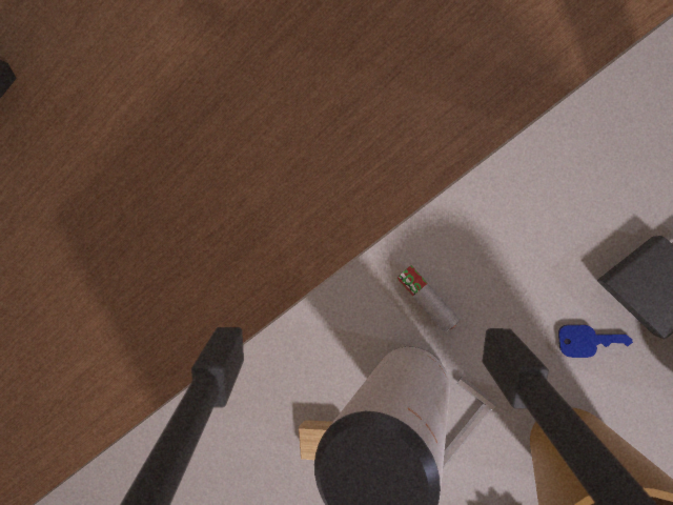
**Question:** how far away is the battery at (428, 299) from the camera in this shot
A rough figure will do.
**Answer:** about 27 cm

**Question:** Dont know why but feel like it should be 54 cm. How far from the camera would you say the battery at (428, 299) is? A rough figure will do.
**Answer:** about 27 cm

